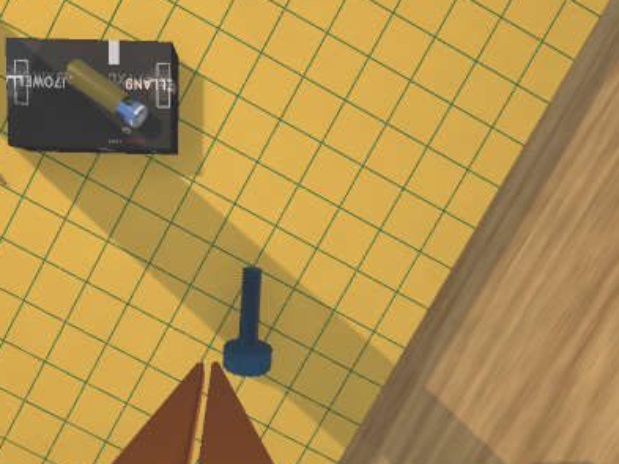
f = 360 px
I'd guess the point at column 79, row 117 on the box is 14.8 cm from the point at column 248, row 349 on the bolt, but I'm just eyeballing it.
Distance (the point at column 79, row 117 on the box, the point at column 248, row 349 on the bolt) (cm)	26.5
